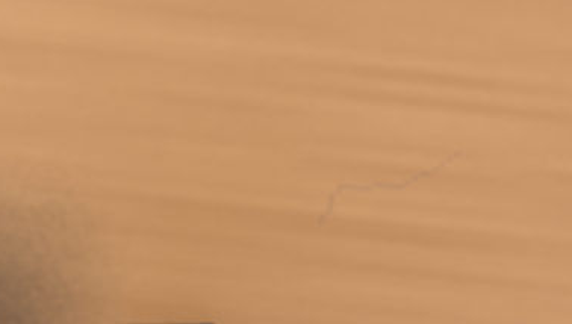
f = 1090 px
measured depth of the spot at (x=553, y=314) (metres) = 0.133
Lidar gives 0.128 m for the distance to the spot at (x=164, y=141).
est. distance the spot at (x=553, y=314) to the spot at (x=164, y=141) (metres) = 0.054
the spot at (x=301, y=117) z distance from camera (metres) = 0.128
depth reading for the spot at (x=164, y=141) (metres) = 0.128
